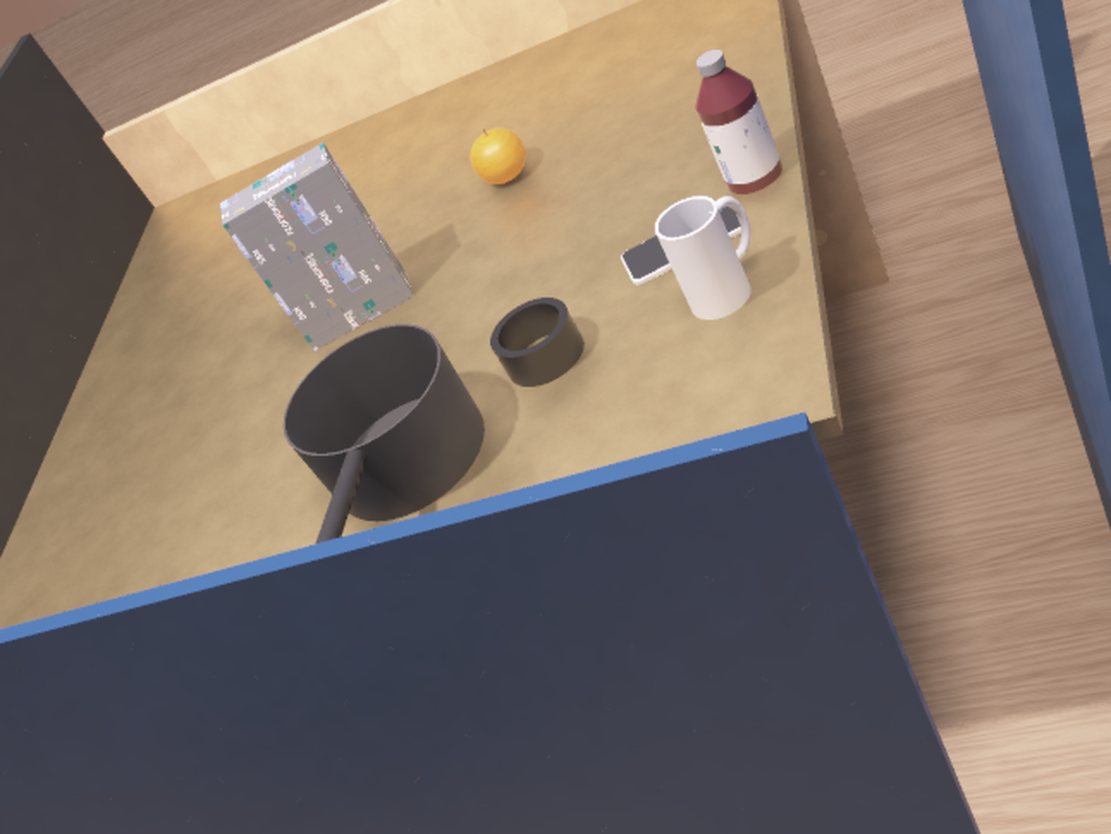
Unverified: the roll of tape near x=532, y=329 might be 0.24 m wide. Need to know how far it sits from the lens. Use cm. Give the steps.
Physical size: about 9.3 cm
Endpoints: (501, 364), (573, 321)
Size in pixels = sqrt((573 - 501)^2 + (364 - 321)^2) = 84 px
Focal length: about 1300 px
Distance = focal length * physical size / size in pixels = 1300 * 9.3 / 84 = 143.9 cm
